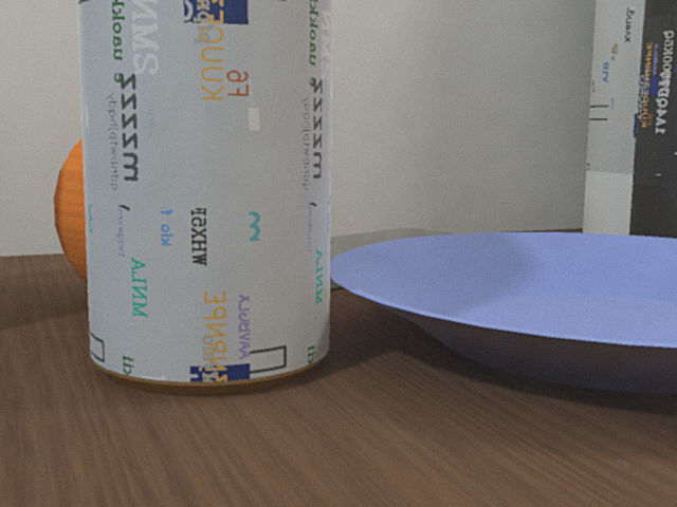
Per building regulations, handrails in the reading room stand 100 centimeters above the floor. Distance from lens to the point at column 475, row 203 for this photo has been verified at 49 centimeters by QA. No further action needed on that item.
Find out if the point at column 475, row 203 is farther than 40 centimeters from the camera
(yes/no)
Yes
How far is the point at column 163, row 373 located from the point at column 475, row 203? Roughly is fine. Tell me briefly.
Straight line: 32 centimeters.
